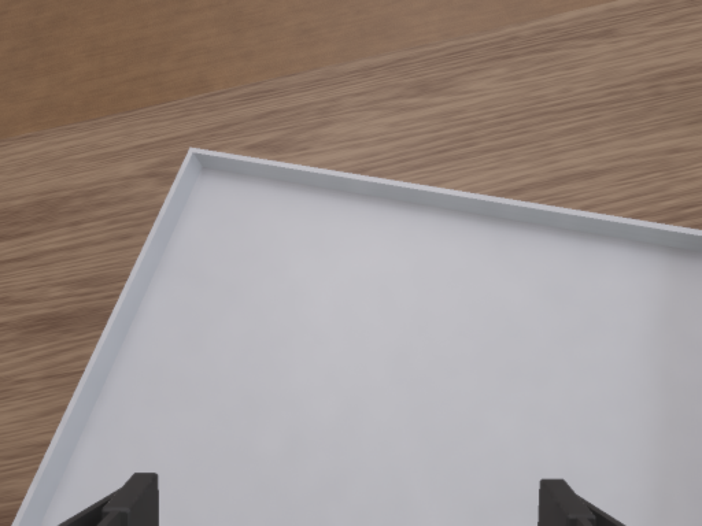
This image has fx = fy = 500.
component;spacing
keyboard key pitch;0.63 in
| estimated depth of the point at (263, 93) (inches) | 13.6 |
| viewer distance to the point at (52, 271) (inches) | 12.1 |
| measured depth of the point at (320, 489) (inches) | 9.2 |
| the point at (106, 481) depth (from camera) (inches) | 9.8 |
